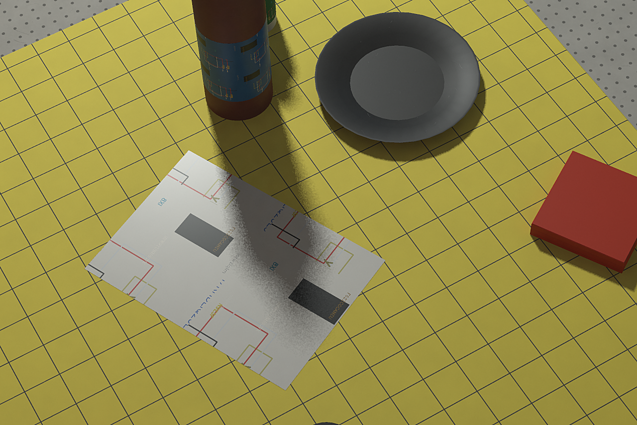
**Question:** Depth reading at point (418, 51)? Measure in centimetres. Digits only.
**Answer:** 211

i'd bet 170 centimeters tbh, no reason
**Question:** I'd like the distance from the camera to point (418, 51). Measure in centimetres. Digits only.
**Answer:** 211

